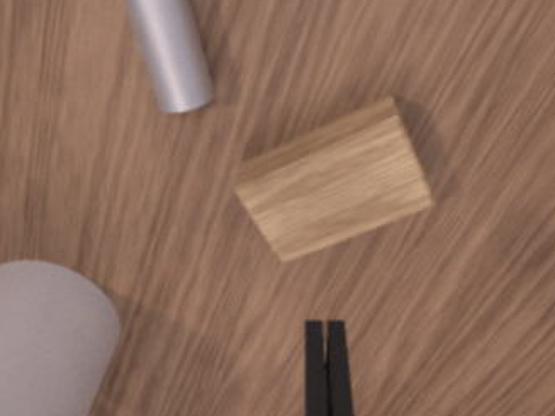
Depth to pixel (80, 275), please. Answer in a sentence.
Pixel (80, 275) is at a depth of 0.267 m.
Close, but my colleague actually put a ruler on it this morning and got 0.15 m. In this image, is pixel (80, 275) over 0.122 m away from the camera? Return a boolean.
True
